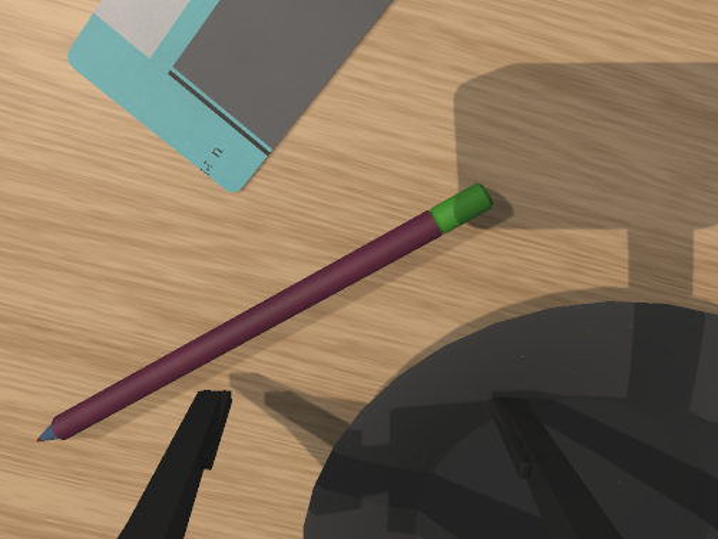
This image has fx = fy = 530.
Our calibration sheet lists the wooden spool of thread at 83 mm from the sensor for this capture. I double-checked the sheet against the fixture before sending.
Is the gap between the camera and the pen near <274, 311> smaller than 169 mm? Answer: yes
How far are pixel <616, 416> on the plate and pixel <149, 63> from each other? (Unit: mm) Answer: ~160 mm
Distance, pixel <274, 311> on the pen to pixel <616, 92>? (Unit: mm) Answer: About 103 mm, straight-line.
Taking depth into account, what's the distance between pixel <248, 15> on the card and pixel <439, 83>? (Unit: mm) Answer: I'd say 50 mm.
